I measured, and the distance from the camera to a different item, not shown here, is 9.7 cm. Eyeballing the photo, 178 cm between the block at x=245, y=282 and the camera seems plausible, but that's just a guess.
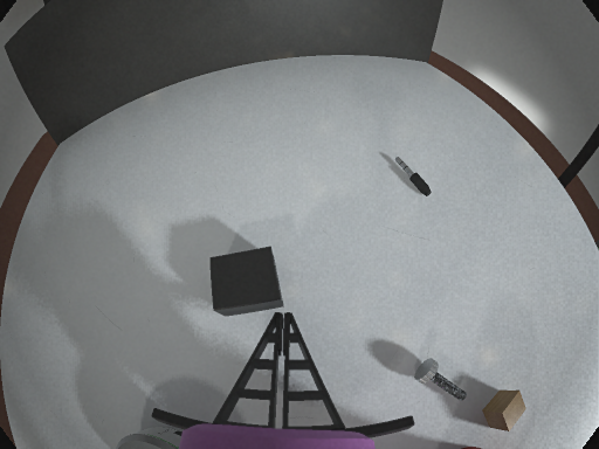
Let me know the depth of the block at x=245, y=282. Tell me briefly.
I'd say 13.9 cm.

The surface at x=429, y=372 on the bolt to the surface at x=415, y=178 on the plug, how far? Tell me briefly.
Roughly 18.2 cm.

